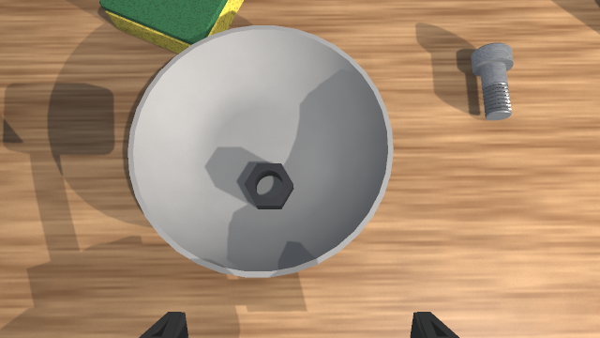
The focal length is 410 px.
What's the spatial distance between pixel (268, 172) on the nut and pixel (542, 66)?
Around 20.6 cm.

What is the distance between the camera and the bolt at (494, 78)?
Around 26.4 cm.

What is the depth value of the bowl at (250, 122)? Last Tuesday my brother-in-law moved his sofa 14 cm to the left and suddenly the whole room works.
Around 27.1 cm.

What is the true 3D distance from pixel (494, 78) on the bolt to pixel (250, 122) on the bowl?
Around 15.9 cm.

